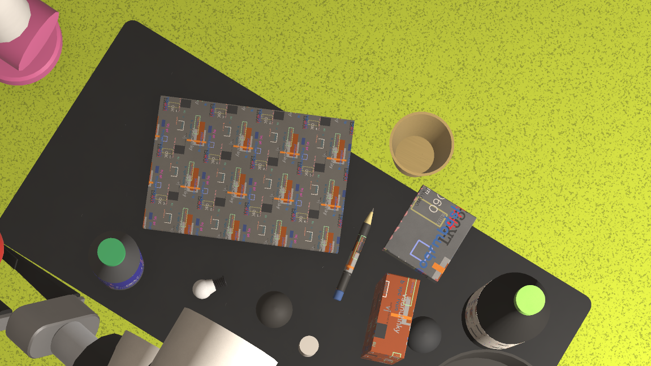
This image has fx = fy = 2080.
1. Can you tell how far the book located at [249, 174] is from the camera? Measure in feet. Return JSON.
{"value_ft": 8}
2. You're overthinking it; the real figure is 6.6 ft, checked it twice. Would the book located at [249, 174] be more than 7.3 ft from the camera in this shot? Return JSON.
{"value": false}
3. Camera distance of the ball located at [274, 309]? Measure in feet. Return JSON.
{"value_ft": 6.5}
